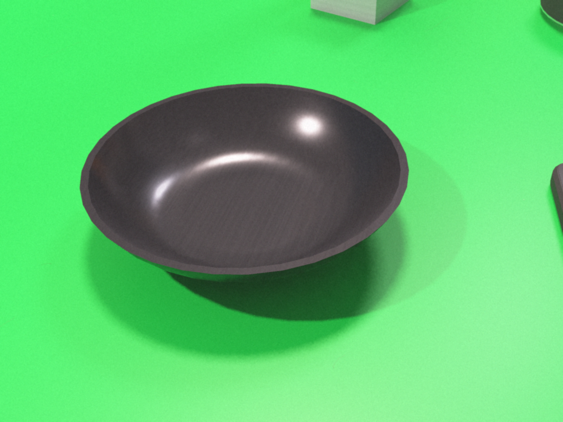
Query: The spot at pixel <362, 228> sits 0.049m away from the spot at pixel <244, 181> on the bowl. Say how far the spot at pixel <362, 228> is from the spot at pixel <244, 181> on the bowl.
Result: 0.049m.
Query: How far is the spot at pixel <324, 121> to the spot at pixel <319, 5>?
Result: 0.12m.
